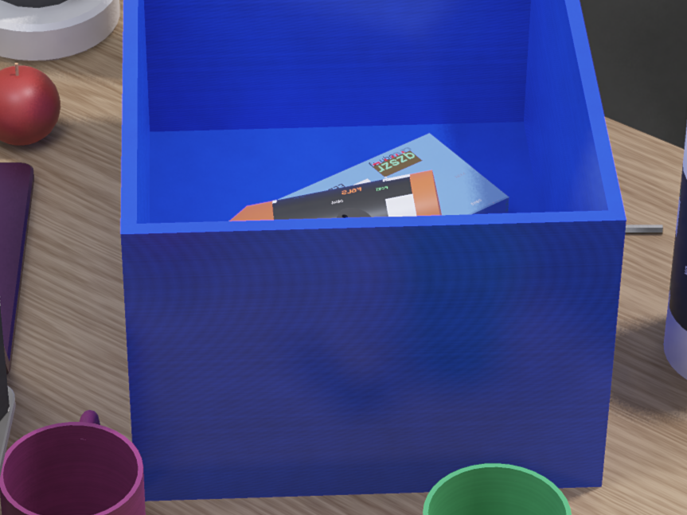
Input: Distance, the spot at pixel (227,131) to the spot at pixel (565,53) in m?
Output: 0.34
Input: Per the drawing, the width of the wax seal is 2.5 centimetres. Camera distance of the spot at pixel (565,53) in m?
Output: 1.83
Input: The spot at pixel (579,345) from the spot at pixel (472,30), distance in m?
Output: 0.39
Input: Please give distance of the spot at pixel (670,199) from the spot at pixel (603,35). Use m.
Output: 1.69
